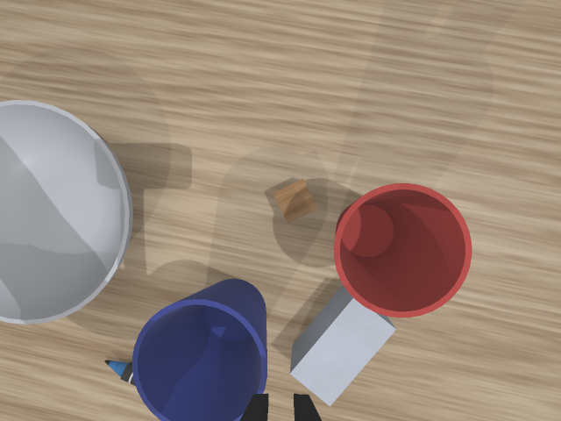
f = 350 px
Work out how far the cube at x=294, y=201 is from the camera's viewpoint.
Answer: about 0.249 metres
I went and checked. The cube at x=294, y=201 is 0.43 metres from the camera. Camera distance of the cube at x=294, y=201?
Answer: 0.43 metres
